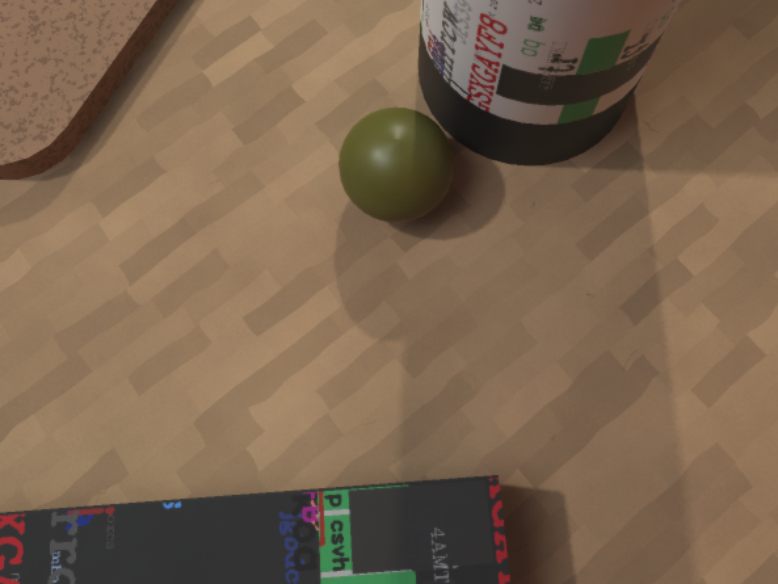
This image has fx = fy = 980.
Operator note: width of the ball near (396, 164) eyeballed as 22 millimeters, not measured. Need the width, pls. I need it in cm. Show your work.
Distance from the camera ≈ 35.1 cm
Edge pixels: (355, 205), (436, 124)
Apparent size = √((436 − 355)² + (205 − 124)²) = 115 px
Physical size = distance from the camera × apparent size ÷ focal length = 35.1 × 115 ÷ 980 = 4.1 cm
